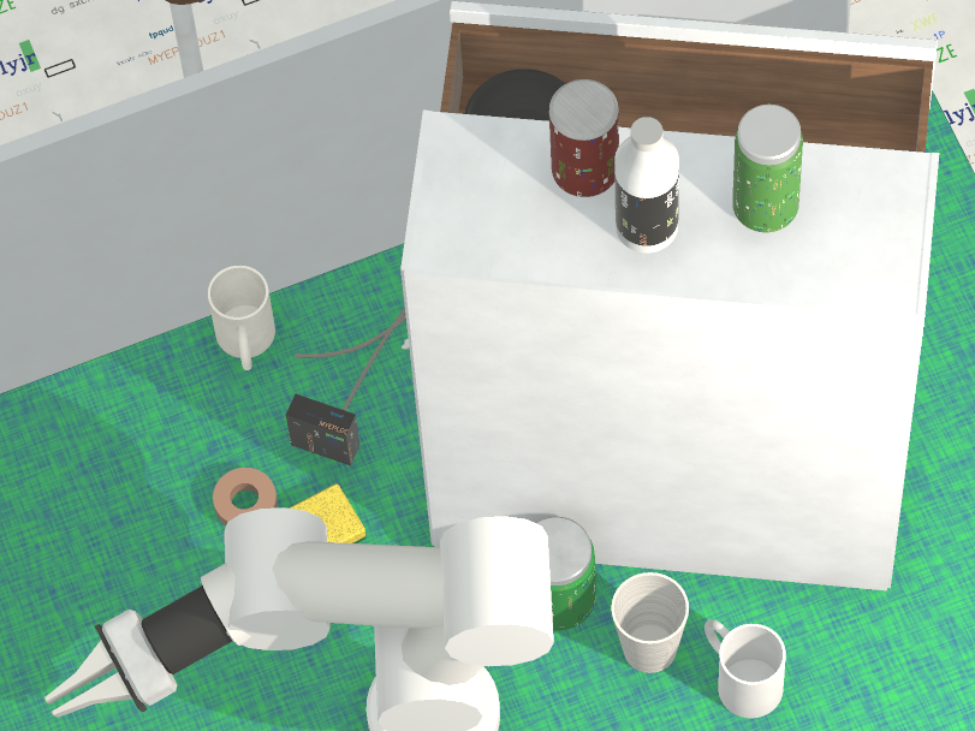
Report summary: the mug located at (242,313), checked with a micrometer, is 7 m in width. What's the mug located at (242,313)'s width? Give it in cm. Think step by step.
7 m can't be right, so I'll go by the picture.
Distance ≈ 490.6 cm
Edges: (213, 323), (272, 311)
Apparent span = sqrt((272 - 213)^2 + (323 - 311)^2) = 60 px
Focal length ≈ 4400 px
Physical span = distance * apparent span / focal length = 490.6 * 60 / 4400 = 6.7 cm
